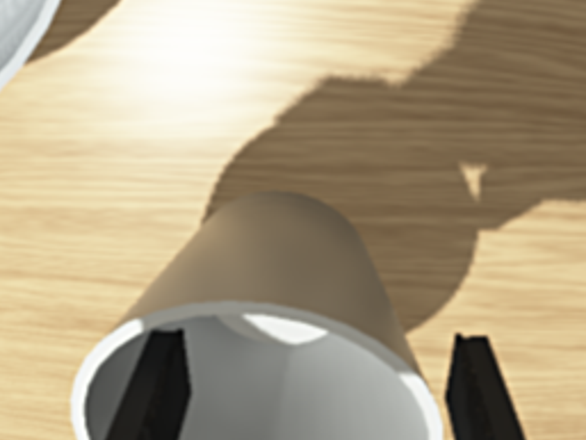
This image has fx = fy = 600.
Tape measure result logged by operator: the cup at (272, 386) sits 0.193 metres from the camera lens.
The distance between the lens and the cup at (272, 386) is 0.193 metres.
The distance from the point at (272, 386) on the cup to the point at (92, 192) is 0.087 metres.
